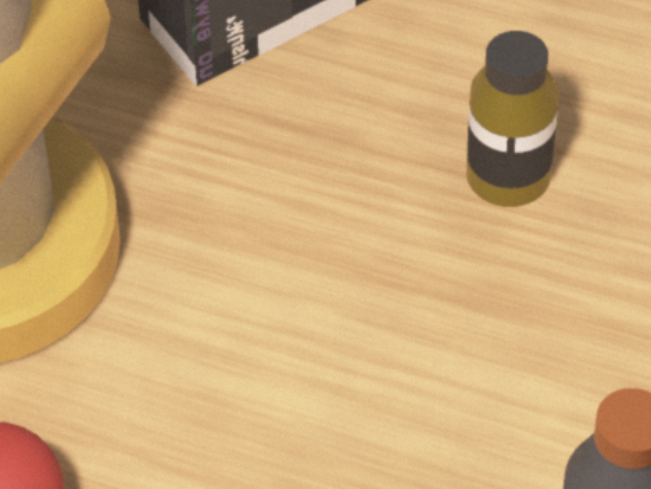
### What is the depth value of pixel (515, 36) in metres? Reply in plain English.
Close to 1.253m.

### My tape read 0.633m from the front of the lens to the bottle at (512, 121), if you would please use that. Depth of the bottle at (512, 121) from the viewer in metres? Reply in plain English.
The answer is 0.633m.

